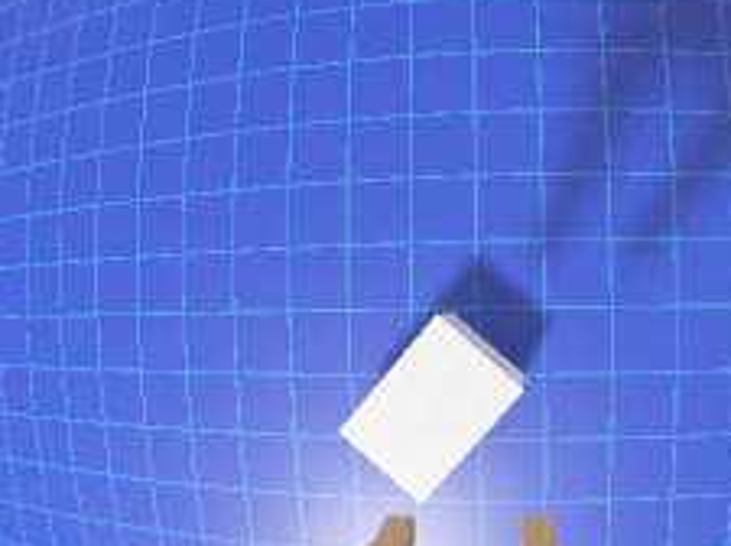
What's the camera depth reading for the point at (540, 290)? 26.4 centimeters
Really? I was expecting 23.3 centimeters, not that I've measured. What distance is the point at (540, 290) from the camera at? 26.4 centimeters
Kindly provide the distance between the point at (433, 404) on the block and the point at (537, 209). 9.8 centimeters
